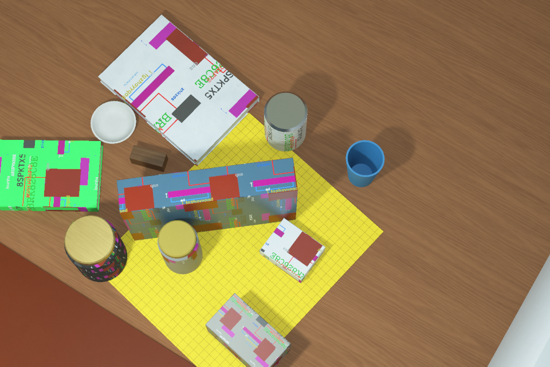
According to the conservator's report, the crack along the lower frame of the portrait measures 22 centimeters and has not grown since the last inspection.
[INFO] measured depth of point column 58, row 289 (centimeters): 256
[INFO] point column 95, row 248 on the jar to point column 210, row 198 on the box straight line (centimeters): 21
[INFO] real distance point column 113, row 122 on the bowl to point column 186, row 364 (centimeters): 83
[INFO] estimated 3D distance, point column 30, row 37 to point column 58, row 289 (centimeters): 83
